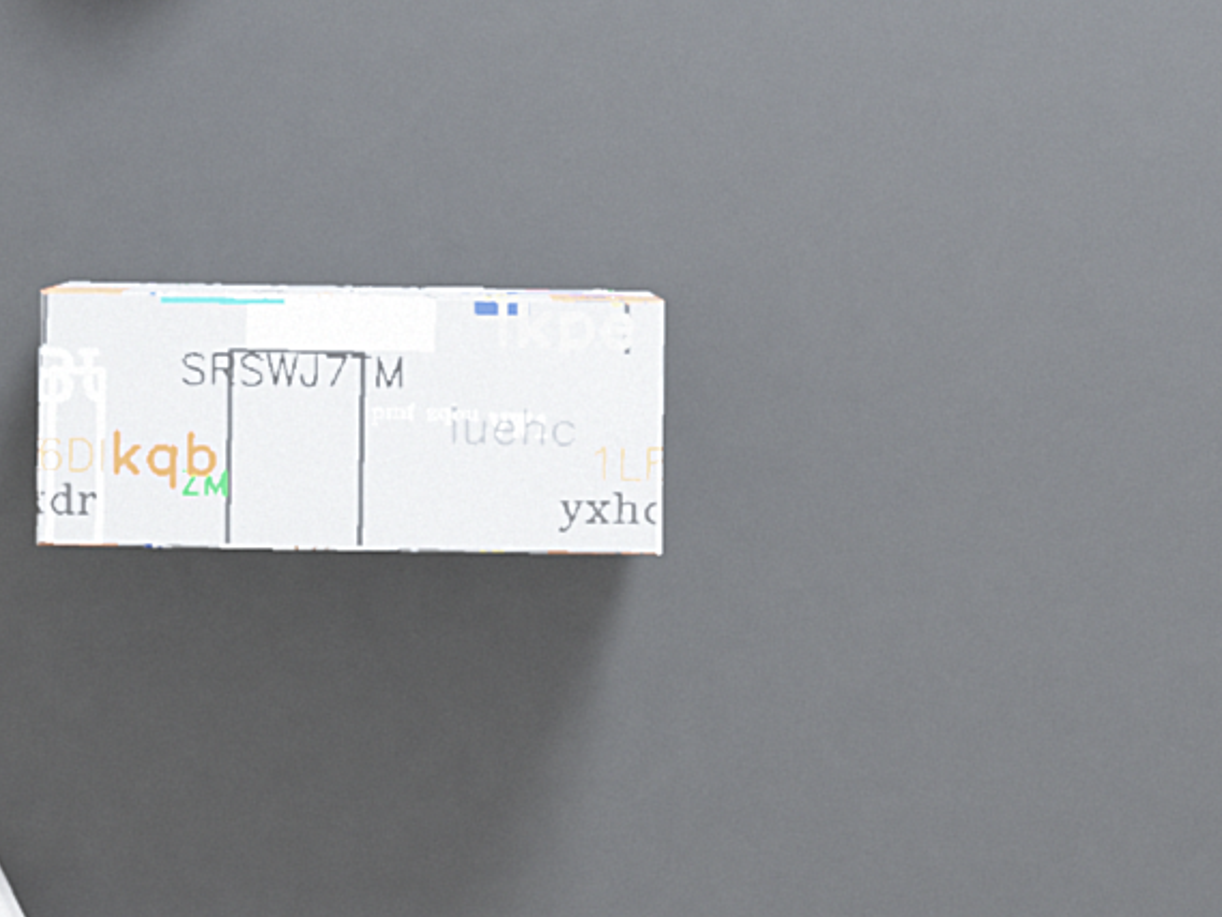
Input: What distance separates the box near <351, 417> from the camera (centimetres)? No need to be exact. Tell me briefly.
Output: 122 centimeters.
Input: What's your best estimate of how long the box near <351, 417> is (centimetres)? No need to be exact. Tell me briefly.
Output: Around 16 centimeters, longest side.
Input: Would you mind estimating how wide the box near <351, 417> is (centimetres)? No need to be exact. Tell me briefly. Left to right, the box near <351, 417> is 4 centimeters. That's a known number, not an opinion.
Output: The stated value is 4 centimeters.
